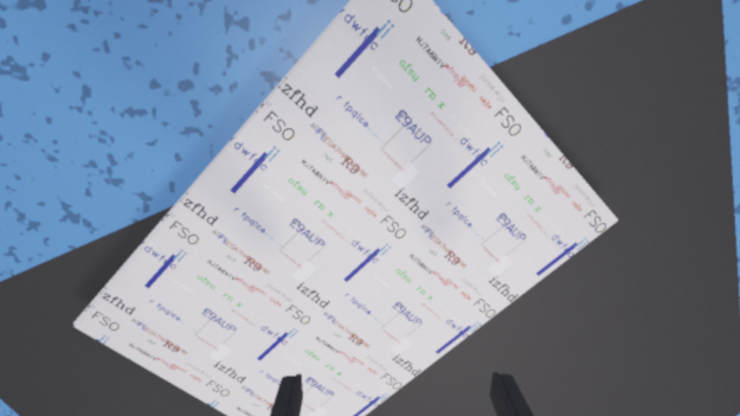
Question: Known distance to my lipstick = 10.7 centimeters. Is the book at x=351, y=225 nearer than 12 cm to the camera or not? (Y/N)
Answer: N

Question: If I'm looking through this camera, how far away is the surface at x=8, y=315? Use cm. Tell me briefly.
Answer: 17.8 cm.

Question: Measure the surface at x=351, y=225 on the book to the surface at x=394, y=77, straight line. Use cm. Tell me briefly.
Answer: That's roughly 5.6 cm.

